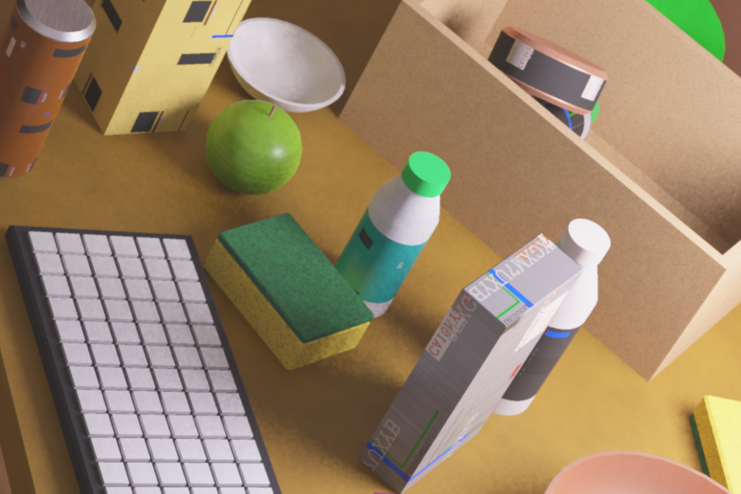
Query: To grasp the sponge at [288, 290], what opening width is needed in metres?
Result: 0.07 meters.
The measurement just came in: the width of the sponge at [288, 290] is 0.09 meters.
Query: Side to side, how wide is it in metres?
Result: 0.09 meters.
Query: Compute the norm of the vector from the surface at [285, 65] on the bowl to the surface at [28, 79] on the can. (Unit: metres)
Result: 0.39 meters.
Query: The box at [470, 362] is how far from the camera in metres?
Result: 2.14 meters.
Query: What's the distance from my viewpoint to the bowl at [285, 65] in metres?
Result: 2.57 meters.
